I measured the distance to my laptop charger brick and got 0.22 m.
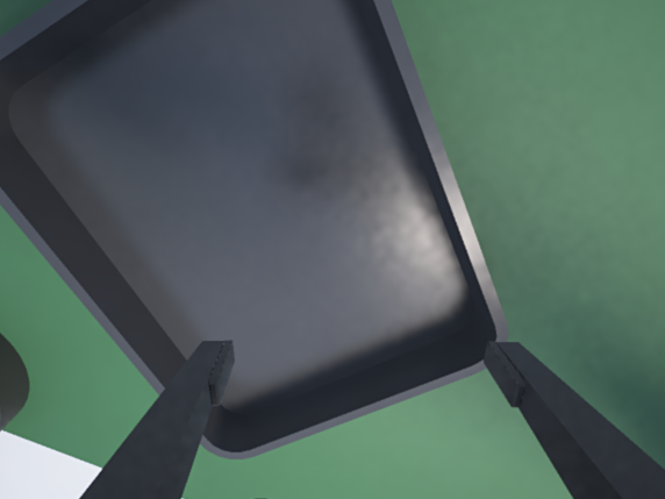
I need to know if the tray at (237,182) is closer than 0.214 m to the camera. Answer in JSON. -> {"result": true}
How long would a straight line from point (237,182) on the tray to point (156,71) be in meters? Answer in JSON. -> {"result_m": 0.058}
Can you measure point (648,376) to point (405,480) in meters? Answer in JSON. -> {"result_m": 0.167}
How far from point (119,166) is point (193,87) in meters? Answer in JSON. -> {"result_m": 0.053}
